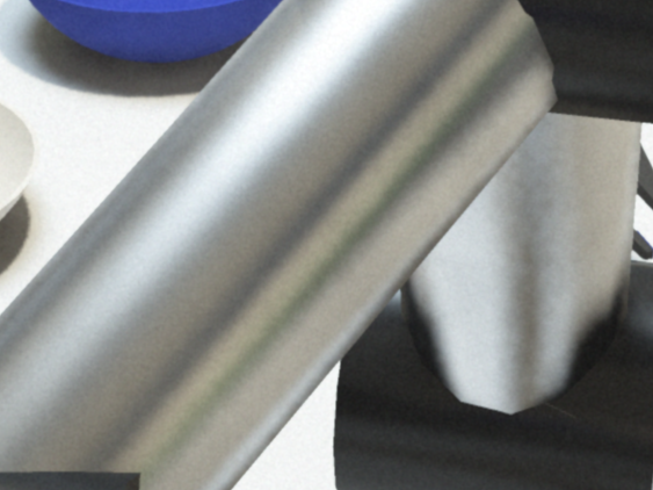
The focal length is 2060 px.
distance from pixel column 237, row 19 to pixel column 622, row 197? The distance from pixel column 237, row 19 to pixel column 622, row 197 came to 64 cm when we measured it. 64 cm.
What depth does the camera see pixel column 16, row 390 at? 44 cm.
